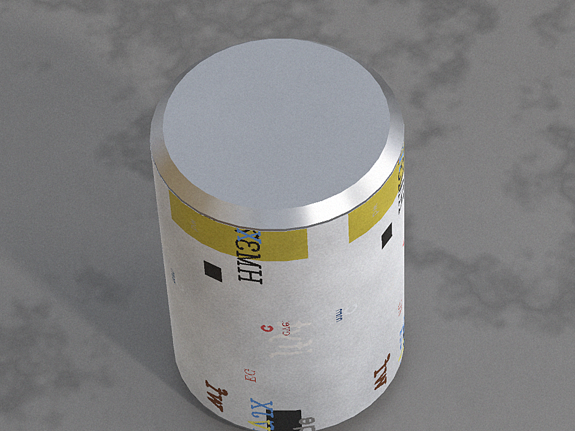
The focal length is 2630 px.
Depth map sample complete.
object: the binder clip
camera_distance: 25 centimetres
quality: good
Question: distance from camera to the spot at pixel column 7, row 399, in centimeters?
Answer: 83.7

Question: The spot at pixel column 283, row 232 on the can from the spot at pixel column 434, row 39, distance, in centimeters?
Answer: 20.7

